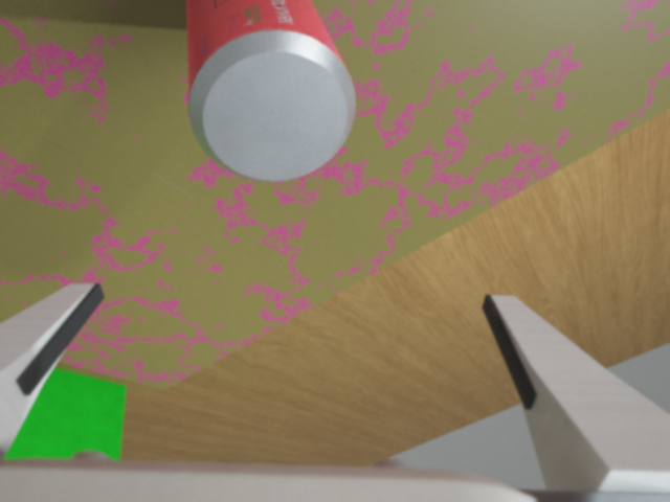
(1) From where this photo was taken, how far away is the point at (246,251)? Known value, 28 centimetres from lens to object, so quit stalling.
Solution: 28 centimetres
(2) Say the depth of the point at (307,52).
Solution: 8.9 centimetres
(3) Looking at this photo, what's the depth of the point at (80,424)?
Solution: 135 centimetres
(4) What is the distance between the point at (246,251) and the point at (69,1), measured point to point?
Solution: 16 centimetres
